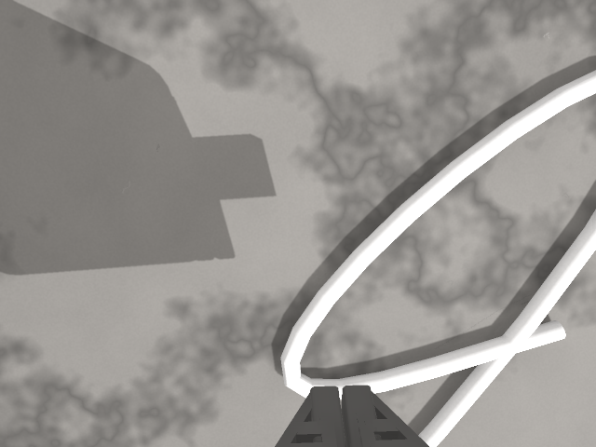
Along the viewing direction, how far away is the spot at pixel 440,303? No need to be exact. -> Around 15 centimeters.
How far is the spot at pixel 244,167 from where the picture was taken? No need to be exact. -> Around 13 centimeters.
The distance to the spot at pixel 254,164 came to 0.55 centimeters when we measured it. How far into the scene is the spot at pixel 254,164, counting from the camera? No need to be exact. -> I think there's been a mix-up: it looks like 13 centimeters, not 0.55 centimeters.
